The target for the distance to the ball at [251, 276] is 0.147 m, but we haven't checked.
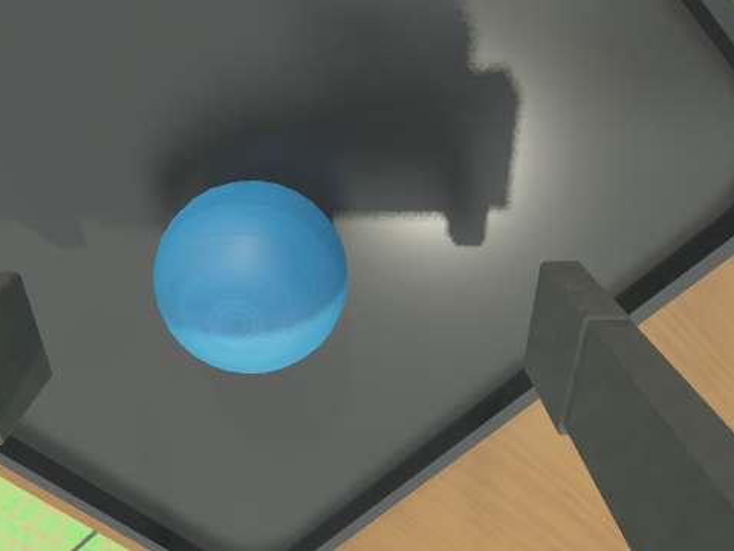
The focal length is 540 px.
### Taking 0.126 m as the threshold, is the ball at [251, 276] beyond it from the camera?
No.

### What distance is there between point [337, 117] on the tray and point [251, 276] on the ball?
0.049 m.

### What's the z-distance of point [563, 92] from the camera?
0.127 m.

